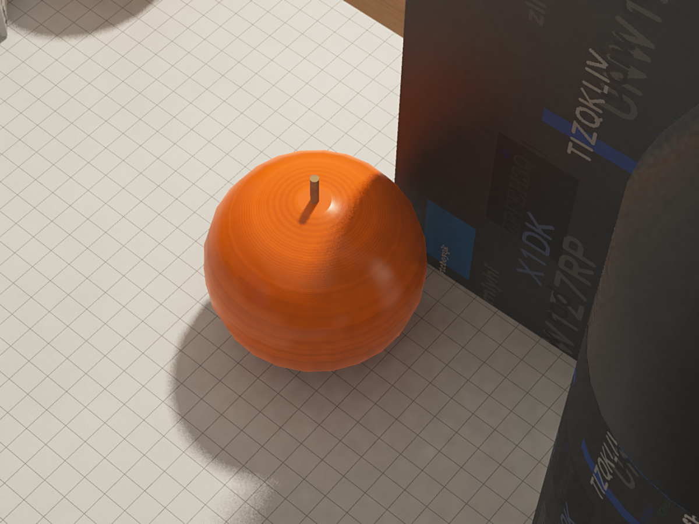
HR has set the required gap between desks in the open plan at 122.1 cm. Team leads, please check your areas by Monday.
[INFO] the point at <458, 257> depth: 45.6 cm
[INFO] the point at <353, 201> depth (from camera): 41.2 cm
